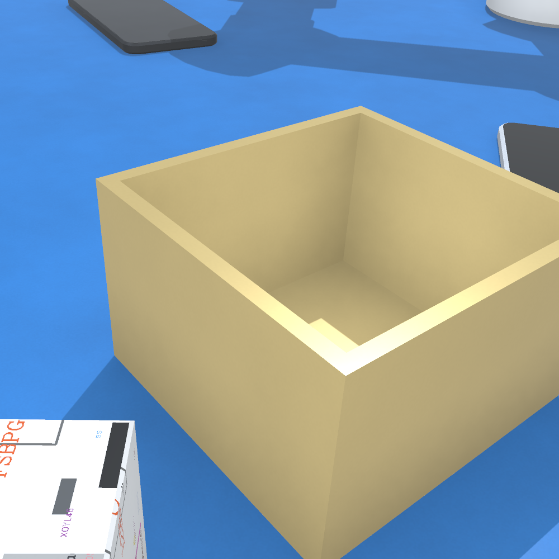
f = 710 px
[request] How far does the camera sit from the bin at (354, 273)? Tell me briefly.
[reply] Depth: 29.6 cm.
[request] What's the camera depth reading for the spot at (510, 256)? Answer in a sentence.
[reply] The spot at (510, 256) sits about 23.5 cm away.
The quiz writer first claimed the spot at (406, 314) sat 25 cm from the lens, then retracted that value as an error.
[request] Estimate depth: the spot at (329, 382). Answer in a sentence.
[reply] The camera is 15.1 cm from the spot at (329, 382).
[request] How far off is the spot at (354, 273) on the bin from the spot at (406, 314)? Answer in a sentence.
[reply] That's roughly 3.2 cm.
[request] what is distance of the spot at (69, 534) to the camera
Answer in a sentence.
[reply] The camera is 12.2 cm from the spot at (69, 534).
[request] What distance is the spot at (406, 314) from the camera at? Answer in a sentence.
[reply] Its depth is about 27.4 cm.
